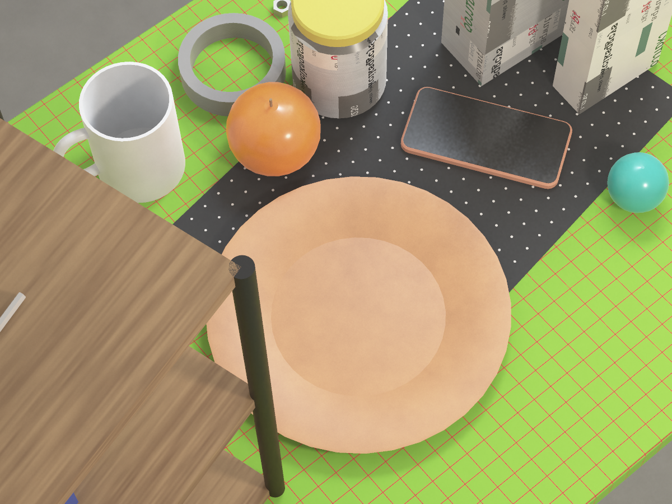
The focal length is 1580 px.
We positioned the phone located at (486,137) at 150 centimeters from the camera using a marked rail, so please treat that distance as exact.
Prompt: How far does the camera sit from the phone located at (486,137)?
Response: From what you told me, 150 centimeters.

